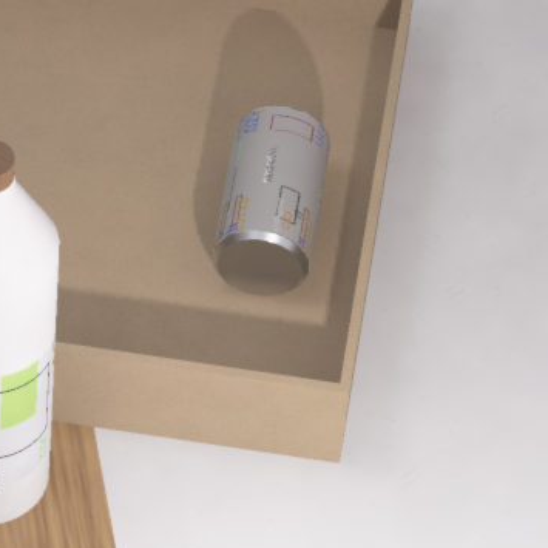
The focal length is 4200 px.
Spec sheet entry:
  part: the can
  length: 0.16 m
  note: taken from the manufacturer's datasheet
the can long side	0.16 m
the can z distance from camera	3.42 m
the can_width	0.08 m
